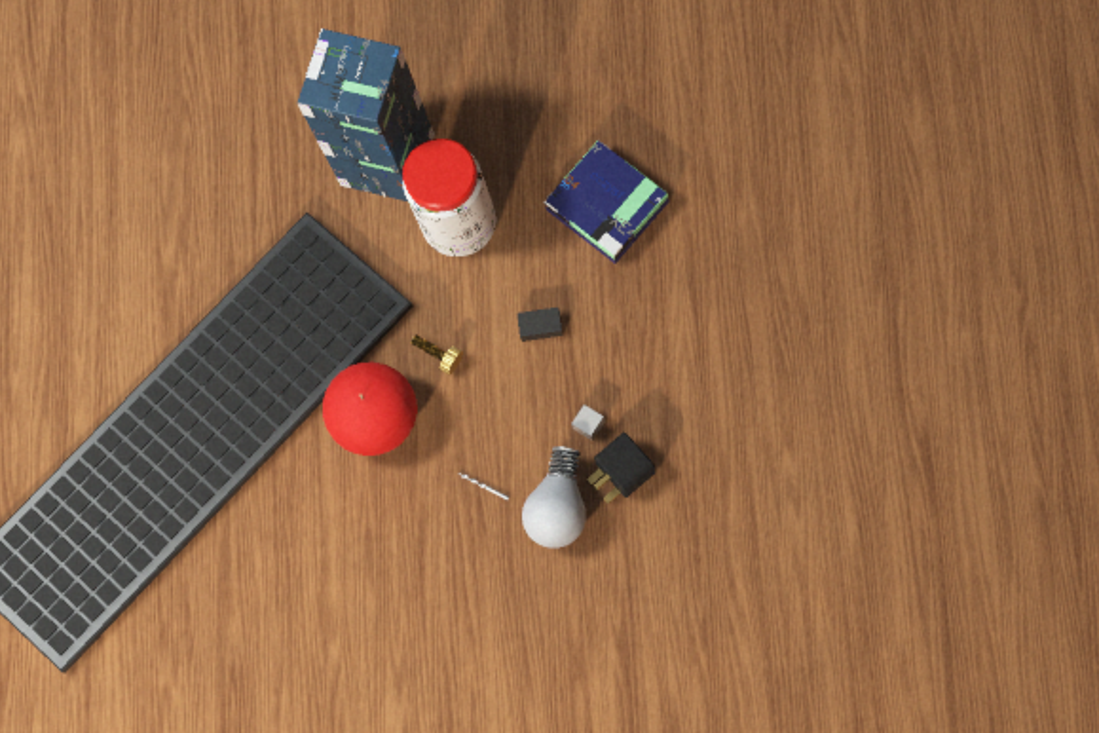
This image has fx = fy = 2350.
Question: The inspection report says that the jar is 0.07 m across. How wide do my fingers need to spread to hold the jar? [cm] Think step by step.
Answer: Actual size = 7.0 cm, as given
So the width is 7.0 cm.
